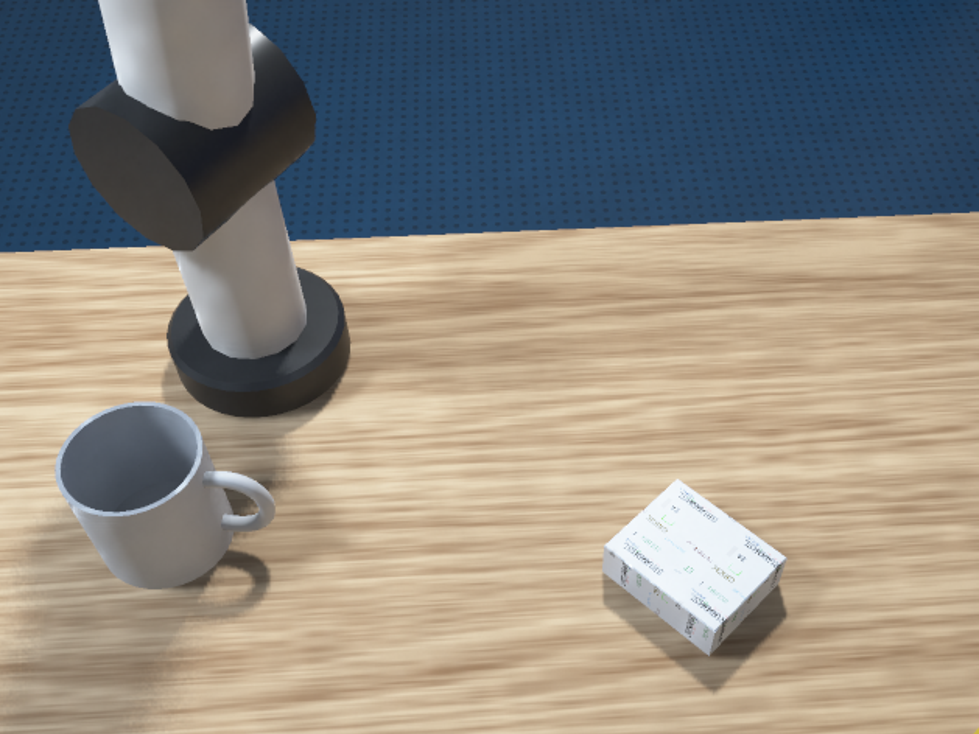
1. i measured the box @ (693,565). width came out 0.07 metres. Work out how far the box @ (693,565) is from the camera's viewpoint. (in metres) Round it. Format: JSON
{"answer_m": 0.52}
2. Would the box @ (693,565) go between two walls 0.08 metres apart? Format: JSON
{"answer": true}
